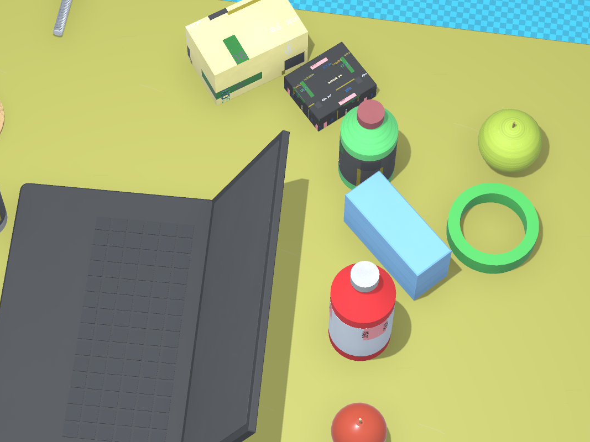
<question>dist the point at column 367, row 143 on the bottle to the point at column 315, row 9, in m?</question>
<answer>1.09 metres</answer>
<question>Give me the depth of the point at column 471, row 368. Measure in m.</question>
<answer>2.11 metres</answer>
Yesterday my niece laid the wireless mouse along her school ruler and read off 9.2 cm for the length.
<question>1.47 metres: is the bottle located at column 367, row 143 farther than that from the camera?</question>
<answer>Yes</answer>
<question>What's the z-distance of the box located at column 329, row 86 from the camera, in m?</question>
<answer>2.22 metres</answer>
